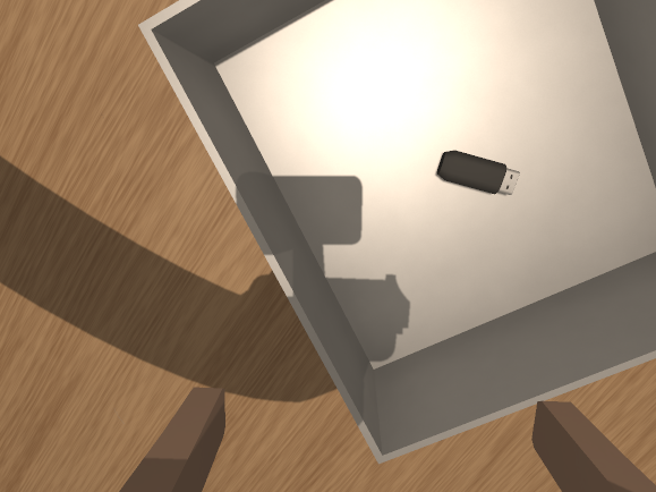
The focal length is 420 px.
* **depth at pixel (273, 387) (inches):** 12.8
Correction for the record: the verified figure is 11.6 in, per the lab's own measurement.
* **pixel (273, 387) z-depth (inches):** 11.6
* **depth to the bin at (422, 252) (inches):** 10.3
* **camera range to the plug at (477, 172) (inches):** 9.3
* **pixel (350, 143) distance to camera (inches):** 9.7
